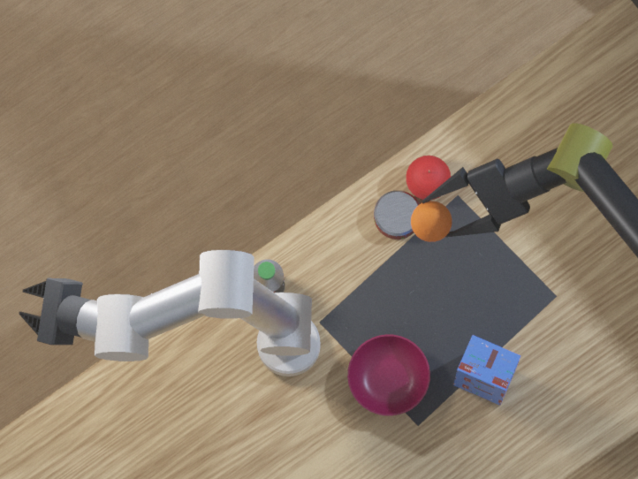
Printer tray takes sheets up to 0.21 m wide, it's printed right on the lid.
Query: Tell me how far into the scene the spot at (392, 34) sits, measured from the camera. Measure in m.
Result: 5.31 m.
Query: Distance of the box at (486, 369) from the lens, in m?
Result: 4.13 m.
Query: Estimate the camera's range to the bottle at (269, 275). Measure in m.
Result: 4.19 m.
